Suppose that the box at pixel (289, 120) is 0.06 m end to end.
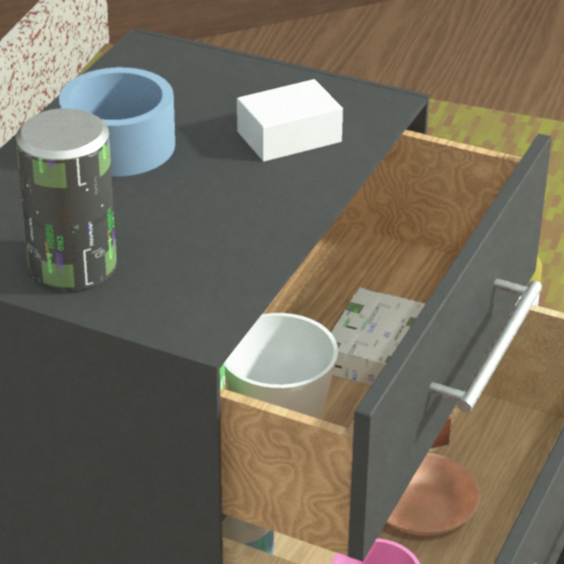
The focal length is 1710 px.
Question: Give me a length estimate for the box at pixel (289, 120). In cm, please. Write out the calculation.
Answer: Physical size ≈ 6.0 cm (given)
Answer: 6.0 cm
